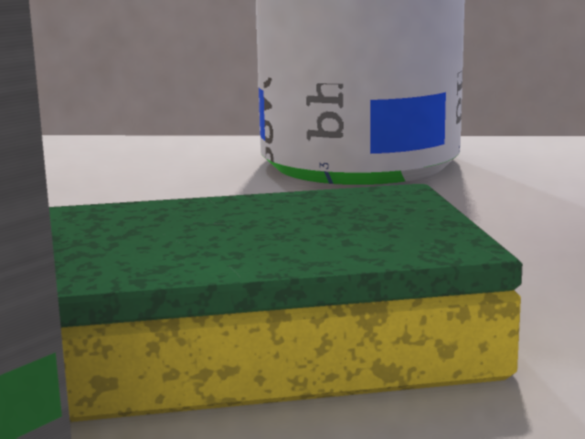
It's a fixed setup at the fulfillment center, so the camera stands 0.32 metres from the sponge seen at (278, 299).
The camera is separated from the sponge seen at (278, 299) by 0.32 metres.
